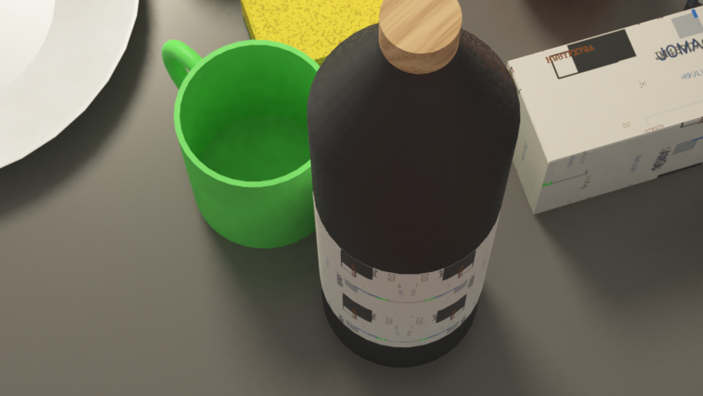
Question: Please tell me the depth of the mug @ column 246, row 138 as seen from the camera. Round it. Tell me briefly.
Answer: The depth is 0.84 meters.

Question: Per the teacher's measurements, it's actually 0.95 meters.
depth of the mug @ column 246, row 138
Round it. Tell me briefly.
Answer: No need to estimate: it's 0.95 meters.

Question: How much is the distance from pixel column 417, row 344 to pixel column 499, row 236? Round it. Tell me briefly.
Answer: I get 0.11 meters.

